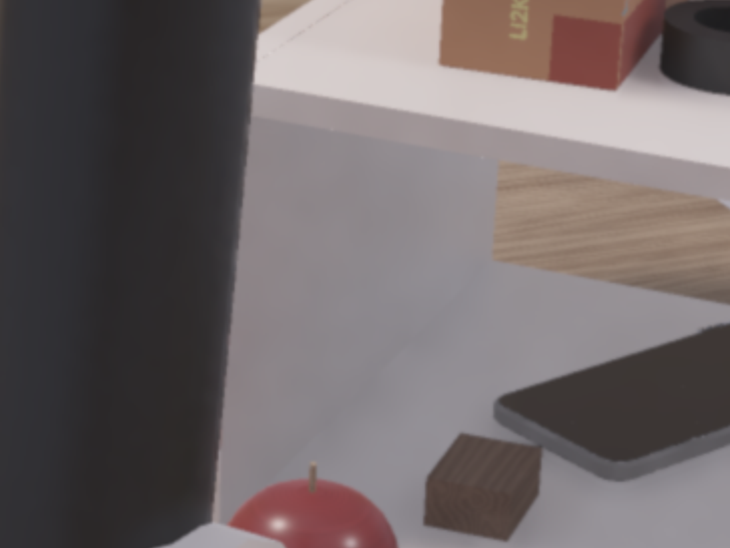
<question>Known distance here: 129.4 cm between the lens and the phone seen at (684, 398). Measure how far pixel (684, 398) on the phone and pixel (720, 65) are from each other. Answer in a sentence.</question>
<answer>The straight-line distance between pixel (684, 398) on the phone and pixel (720, 65) is 23.2 cm.</answer>
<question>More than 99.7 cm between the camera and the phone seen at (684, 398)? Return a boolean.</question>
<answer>True</answer>
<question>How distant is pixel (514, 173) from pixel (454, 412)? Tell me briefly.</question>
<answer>Between pixel (454, 412) and pixel (514, 173), the distance is 36 cm.</answer>
